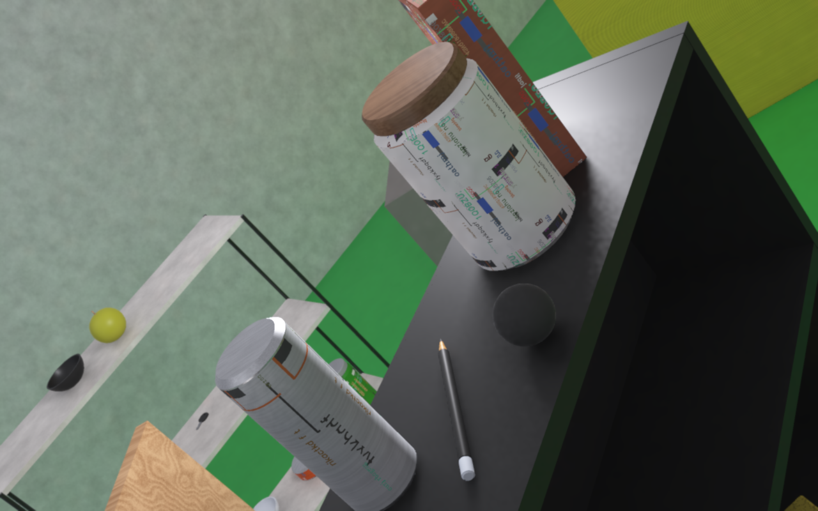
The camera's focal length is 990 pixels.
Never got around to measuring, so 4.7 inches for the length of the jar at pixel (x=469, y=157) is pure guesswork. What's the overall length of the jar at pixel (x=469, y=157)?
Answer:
~6.5 inches.
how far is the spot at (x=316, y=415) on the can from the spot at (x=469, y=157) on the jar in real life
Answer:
~7.9 inches.
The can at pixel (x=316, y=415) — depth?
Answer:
~22.2 inches.
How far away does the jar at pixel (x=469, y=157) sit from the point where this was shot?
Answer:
~25.6 inches.
